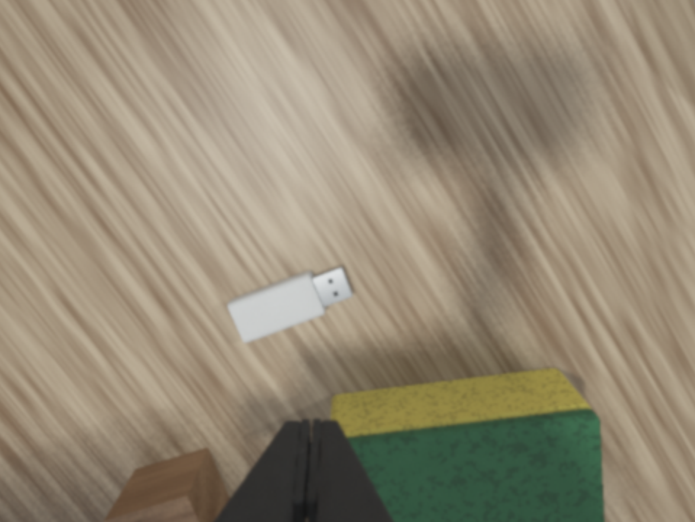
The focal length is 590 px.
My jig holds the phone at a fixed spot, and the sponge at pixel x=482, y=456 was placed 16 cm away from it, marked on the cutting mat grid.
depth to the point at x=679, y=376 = 18.9 cm
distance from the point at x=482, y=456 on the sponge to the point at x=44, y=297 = 13.9 cm
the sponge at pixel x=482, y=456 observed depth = 16 cm
